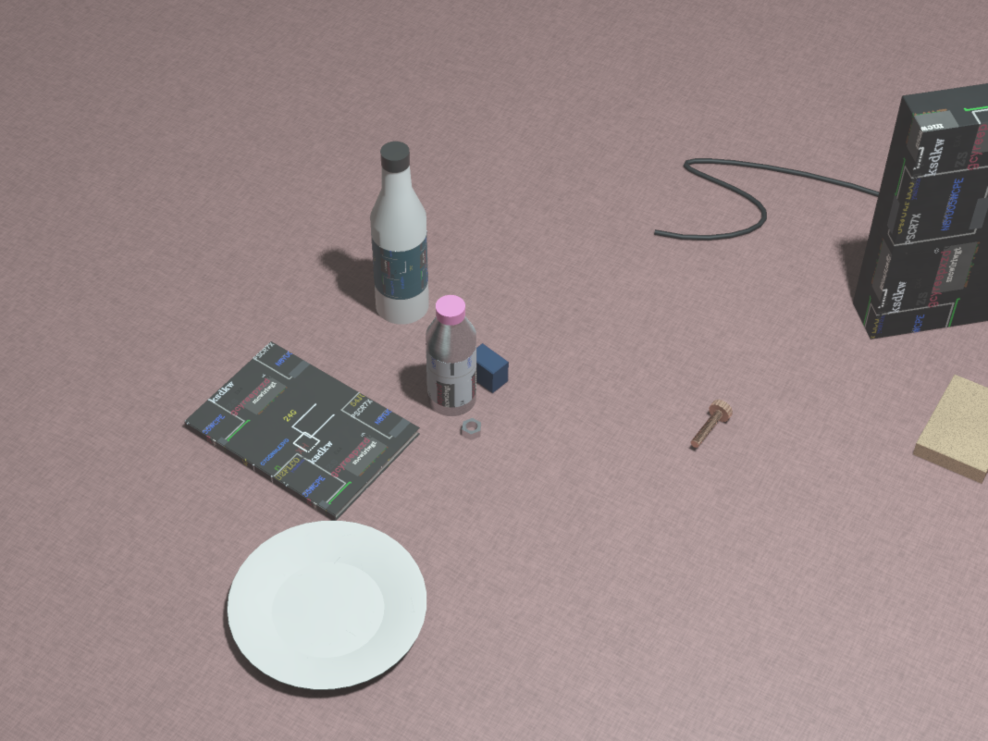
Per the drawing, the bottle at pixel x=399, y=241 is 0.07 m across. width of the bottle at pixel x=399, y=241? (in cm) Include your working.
Actual size ≈ 7.0 cm (as stated)
No estimate is needed, so the answer is 7.0 cm.
